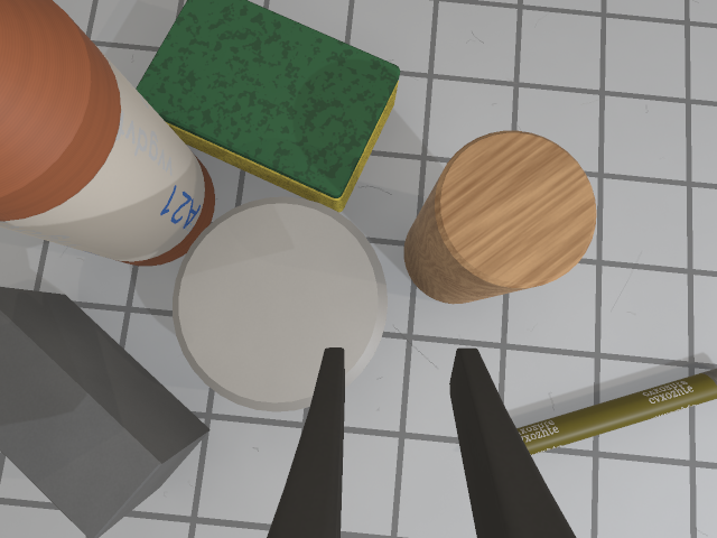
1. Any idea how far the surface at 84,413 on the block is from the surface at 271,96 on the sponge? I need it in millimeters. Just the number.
139
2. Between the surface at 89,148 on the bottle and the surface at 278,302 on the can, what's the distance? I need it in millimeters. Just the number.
80
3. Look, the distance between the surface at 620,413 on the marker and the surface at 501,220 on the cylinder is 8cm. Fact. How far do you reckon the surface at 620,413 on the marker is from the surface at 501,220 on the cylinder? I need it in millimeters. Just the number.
80
